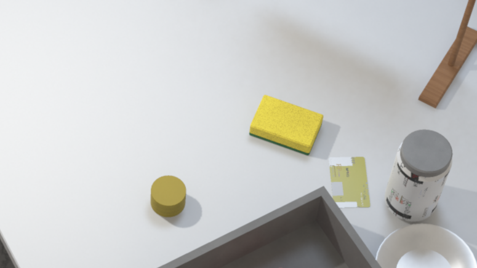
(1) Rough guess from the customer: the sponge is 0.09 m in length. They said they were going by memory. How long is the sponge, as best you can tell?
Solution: About 0.1 m, I think.
